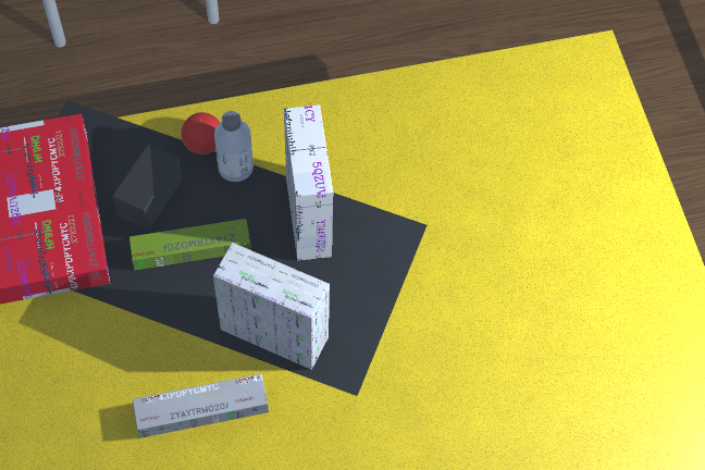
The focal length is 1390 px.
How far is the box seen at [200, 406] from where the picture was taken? About 2.06 meters.
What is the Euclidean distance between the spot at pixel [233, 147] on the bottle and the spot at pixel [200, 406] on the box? About 0.41 meters.
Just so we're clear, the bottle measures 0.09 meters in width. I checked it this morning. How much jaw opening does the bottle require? 0.09 meters.
